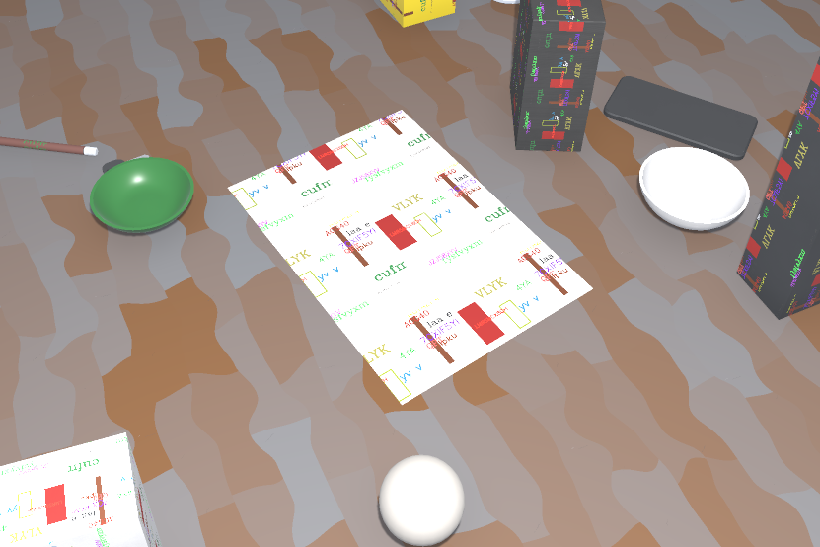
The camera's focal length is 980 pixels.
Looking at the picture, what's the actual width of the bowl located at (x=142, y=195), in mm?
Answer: 94 millimeters
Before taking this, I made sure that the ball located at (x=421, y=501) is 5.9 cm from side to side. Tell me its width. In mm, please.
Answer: 59 millimeters
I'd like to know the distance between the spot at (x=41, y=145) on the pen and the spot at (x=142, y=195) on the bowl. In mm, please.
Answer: 131 millimeters
